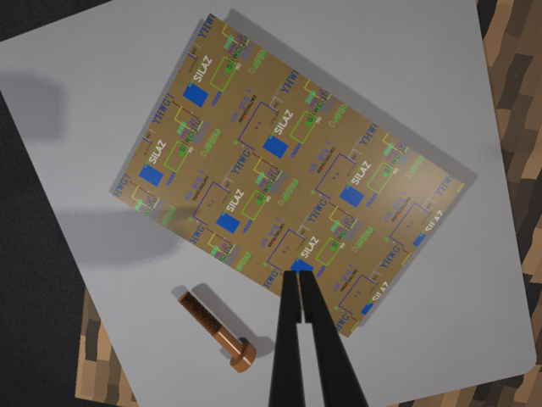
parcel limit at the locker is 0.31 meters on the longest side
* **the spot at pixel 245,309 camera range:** 0.236 meters.
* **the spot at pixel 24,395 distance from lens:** 1.296 meters.
